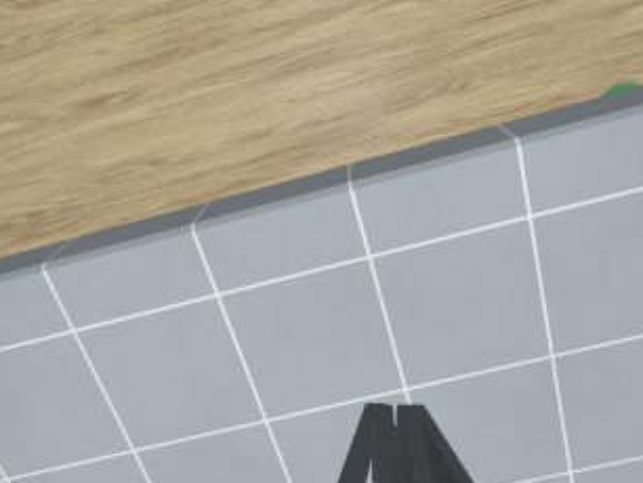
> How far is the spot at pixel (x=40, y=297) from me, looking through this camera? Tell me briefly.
I'd say 20.5cm.
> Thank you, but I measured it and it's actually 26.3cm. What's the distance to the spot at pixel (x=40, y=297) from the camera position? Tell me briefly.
No need to estimate: it's 26.3cm.
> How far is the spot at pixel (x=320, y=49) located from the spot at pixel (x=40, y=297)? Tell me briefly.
Straight line: 86.7cm.
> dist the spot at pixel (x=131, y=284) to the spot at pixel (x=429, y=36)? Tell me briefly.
89.3cm
